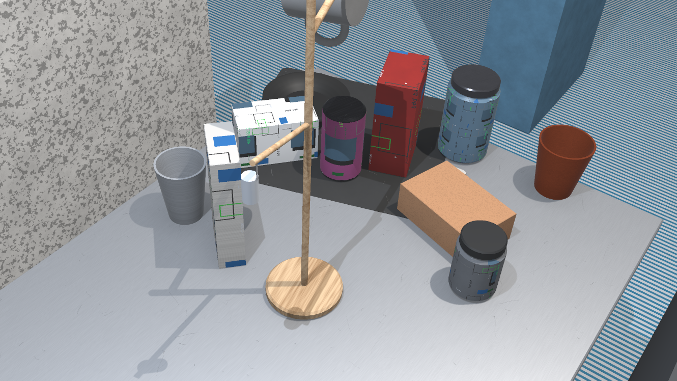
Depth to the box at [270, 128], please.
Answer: Depth: 114.5 centimetres.
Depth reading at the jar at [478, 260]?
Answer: It's 94.9 centimetres away.
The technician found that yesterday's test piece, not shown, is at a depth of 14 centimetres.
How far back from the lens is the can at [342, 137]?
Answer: That's 110.9 centimetres.
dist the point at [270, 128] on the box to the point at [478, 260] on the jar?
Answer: Roughly 39.1 centimetres.
